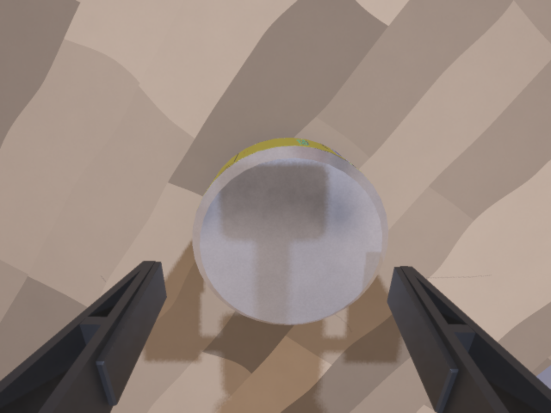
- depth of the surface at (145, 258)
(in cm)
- Roughly 17.5 centimetres.
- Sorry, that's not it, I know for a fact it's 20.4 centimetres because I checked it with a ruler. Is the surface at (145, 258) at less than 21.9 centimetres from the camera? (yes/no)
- Yes.
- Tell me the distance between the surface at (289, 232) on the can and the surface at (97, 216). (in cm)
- Roughly 12 centimetres.
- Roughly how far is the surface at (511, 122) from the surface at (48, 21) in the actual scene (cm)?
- Roughly 25.1 centimetres.
